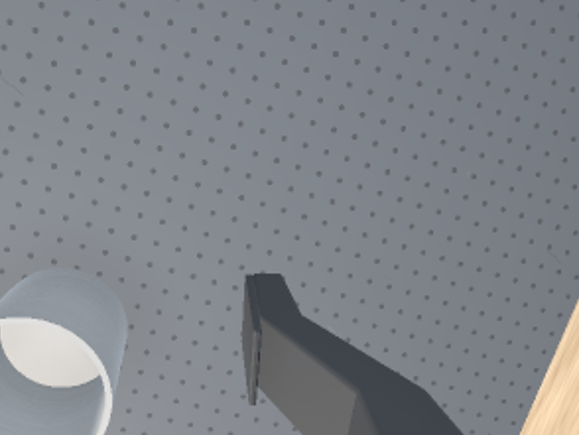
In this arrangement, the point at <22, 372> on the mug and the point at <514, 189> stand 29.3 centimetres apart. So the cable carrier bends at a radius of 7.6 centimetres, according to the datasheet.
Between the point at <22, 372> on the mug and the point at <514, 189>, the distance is 29.3 centimetres.
